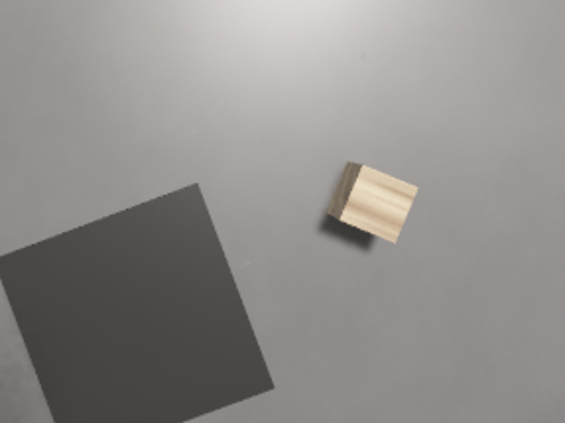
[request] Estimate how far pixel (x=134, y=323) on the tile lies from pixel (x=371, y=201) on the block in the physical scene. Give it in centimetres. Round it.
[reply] As the crow flies, pixel (x=371, y=201) on the block to pixel (x=134, y=323) on the tile is 10 centimetres.
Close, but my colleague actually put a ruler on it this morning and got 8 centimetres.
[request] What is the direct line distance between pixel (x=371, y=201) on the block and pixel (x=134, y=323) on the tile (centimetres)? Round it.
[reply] Measured in 3D, the distance from pixel (x=371, y=201) on the block to pixel (x=134, y=323) on the tile is 8 centimetres.
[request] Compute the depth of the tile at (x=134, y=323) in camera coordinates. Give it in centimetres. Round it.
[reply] The distance from the camera to the tile at (x=134, y=323) is 22 centimetres.
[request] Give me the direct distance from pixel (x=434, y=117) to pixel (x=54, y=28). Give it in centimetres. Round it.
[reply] The 3D distance between pixel (x=434, y=117) and pixel (x=54, y=28) comes to 12 centimetres.
